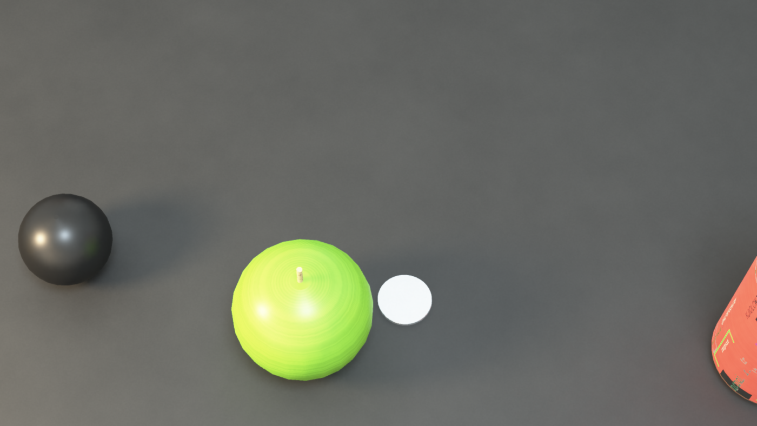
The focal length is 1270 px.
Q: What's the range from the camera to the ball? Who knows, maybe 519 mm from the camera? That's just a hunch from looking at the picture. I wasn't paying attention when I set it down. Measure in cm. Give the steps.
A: Real size ~ 4.2 cm
Edges: (18, 239), (112, 239)
Size in the image = 112 - 18 = 94 px
Distance = focal length * real size / size in the image = 1270 * 4.2 / 94 = 56.7 cm
